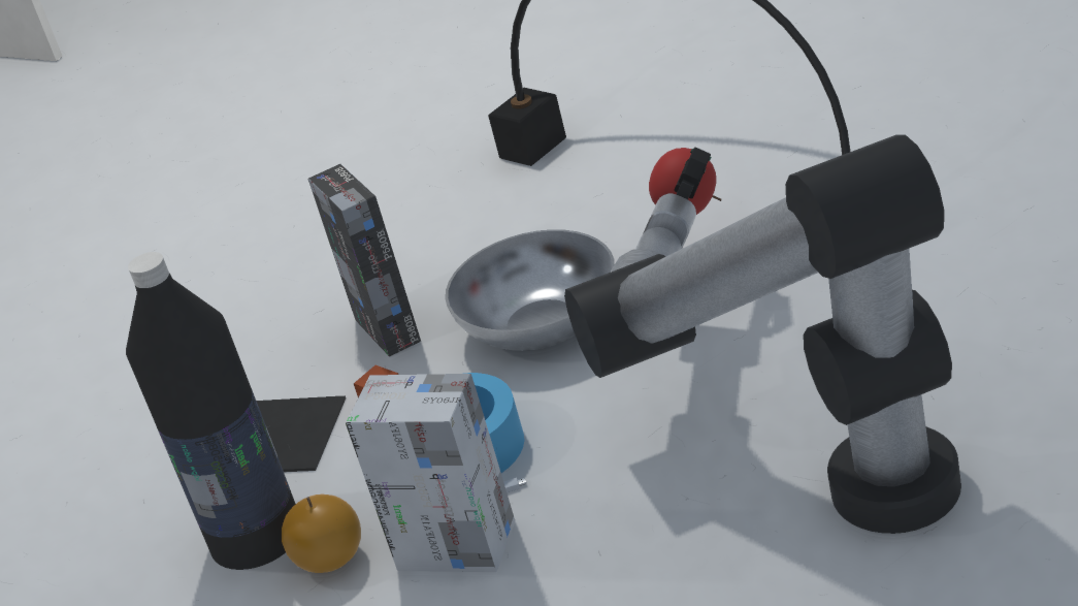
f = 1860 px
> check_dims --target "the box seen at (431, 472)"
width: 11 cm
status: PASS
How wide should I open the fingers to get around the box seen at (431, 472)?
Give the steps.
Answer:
Actual size = 11.0 cm (your figure)
There's nothing to calculate: the width is 11.0 cm.
